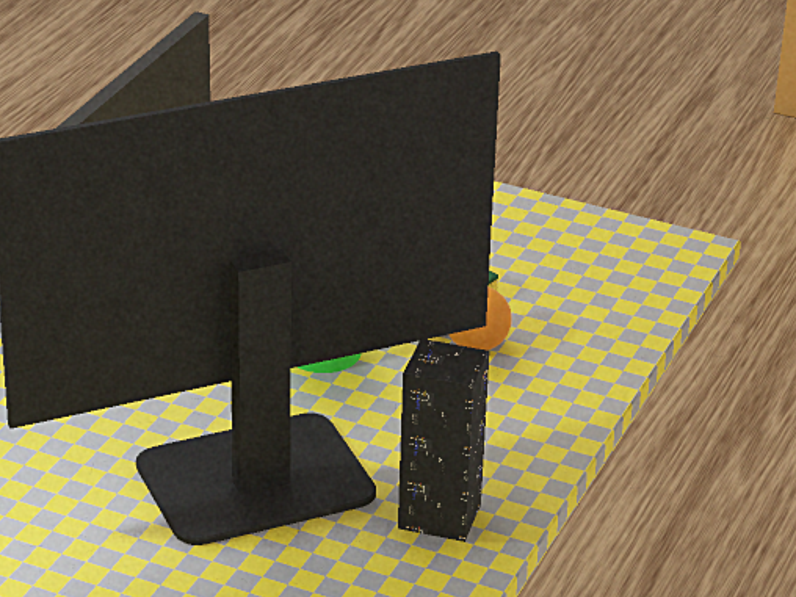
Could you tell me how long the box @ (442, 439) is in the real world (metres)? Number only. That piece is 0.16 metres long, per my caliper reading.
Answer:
0.16
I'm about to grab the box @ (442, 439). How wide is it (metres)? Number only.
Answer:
0.07
